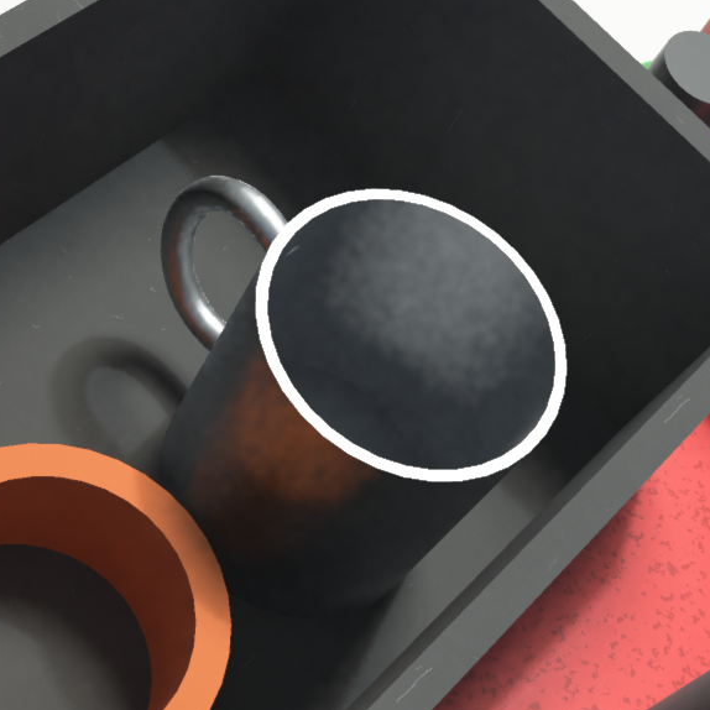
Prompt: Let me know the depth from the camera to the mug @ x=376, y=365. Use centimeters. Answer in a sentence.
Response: In camera coordinates, the mug @ x=376, y=365 has a depth of 54.5 centimetres.

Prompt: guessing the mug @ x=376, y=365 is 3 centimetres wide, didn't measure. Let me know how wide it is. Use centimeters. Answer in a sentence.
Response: The true width of the mug @ x=376, y=365 is 11.1 centimetres.

